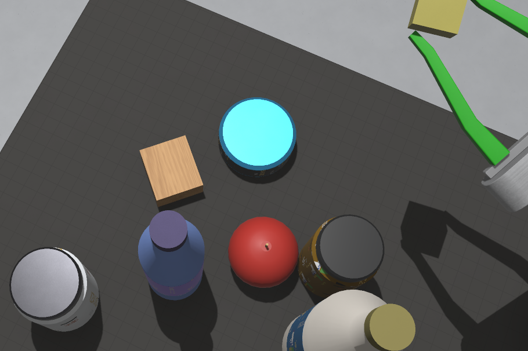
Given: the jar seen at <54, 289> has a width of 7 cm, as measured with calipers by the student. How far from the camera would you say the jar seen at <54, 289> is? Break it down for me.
Physical span = 7.0 cm (as stated)
Edge pixels: (26, 318), (81, 263)
Apparent span = sqrt((81 - 26)^2 + (318 - 263)^2) = 78 px
Focal length: about 740 px
Distance from the camera = focal length * physical span / apparent span = 740 * 7.0 / 78 = 66.4 cm
